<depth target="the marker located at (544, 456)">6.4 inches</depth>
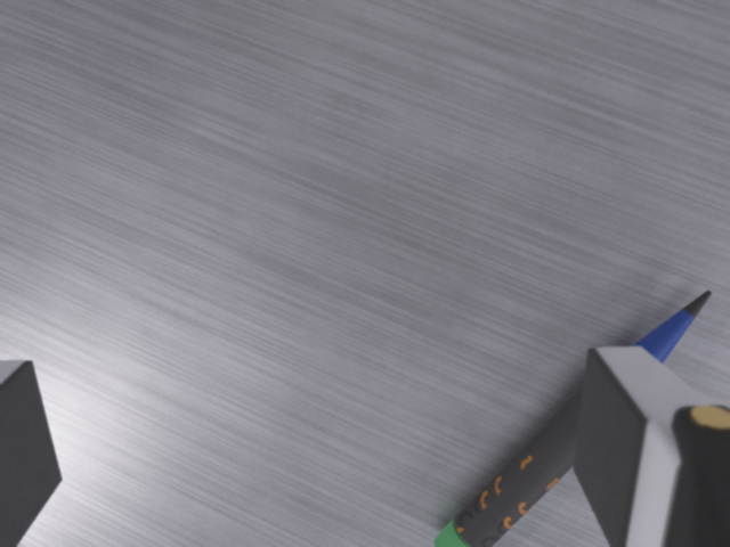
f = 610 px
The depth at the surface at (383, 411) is 7.2 inches.
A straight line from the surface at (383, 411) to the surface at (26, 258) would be 5 inches long.
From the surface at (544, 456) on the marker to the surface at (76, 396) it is 6 inches.
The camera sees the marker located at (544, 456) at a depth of 6.4 inches.
